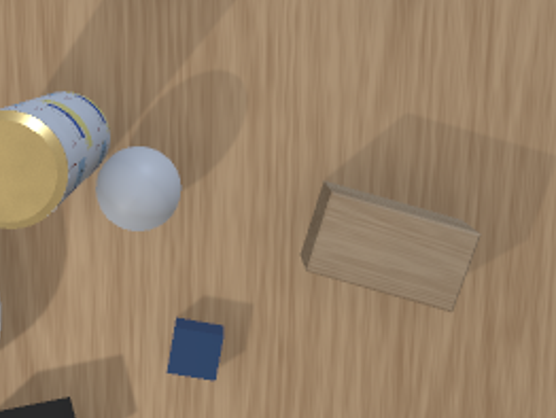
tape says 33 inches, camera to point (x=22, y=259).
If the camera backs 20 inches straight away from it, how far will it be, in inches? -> That would be 53 inches.
